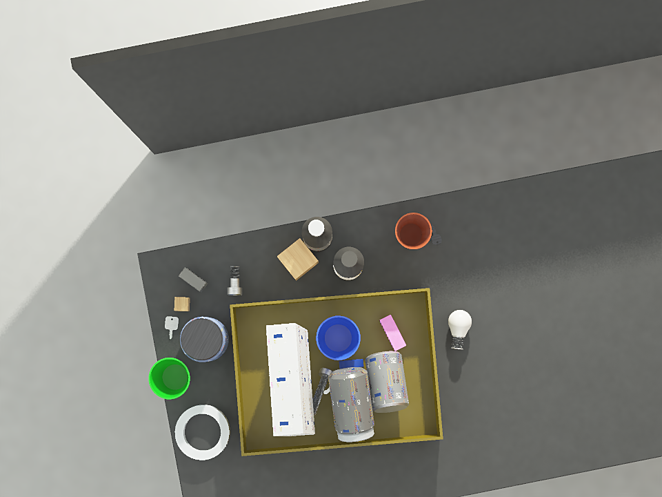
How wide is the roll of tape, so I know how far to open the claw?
0.11 meters
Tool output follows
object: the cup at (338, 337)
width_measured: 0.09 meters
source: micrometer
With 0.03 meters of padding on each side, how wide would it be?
0.15 meters
